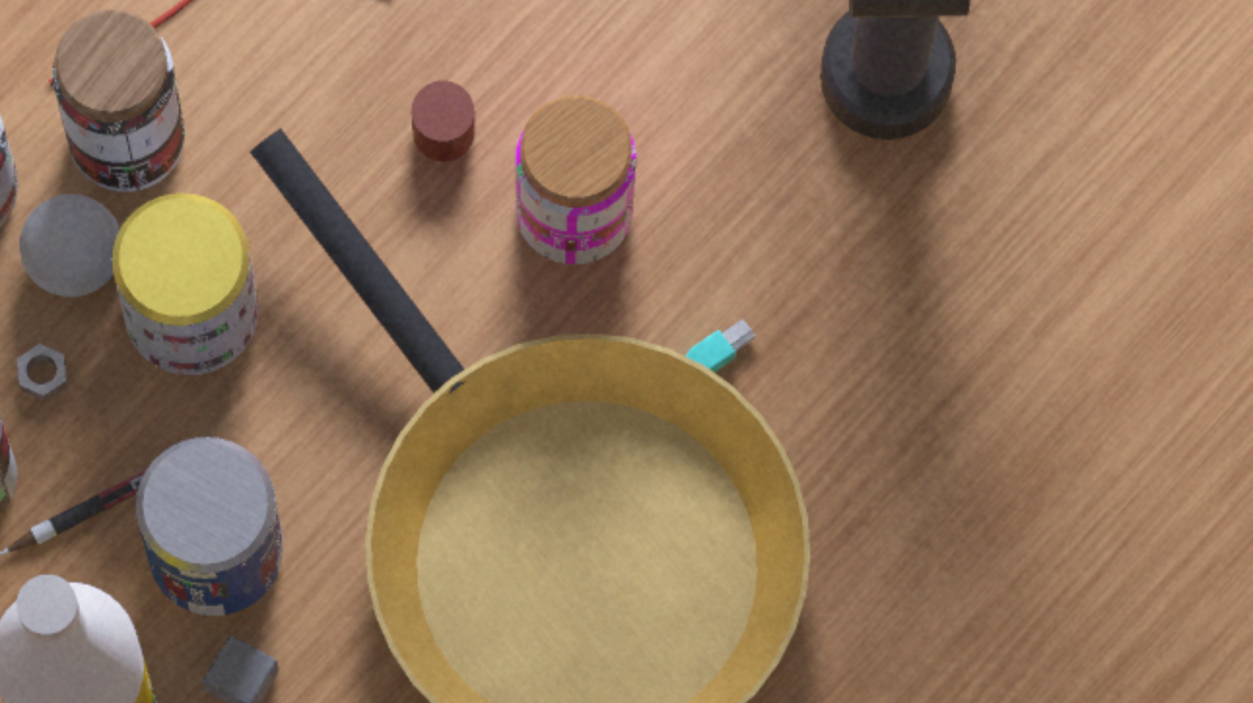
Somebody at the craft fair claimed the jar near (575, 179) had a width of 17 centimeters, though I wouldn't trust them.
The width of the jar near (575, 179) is 6 centimeters.
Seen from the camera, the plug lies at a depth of 312 centimeters.
